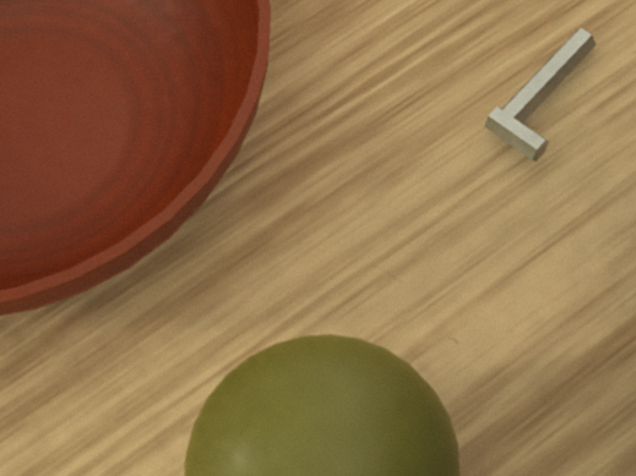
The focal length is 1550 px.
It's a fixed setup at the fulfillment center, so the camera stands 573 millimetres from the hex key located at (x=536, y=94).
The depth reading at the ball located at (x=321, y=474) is 439 millimetres.
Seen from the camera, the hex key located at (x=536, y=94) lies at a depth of 573 millimetres.
